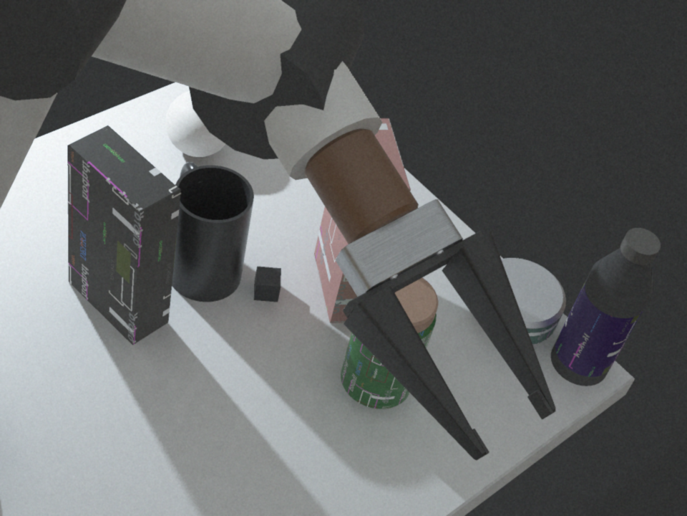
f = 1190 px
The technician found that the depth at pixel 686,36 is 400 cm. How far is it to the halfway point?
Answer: 200 cm
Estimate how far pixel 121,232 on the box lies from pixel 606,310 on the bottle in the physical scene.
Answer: ~55.1 cm
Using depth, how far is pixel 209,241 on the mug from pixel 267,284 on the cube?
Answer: ~11.2 cm
